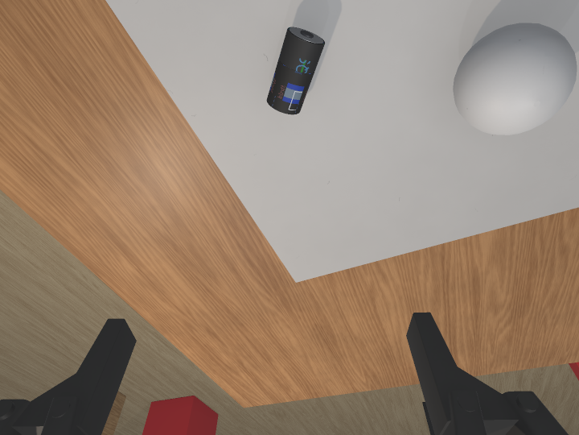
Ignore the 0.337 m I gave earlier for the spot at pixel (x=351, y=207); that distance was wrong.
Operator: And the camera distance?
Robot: 0.342 m
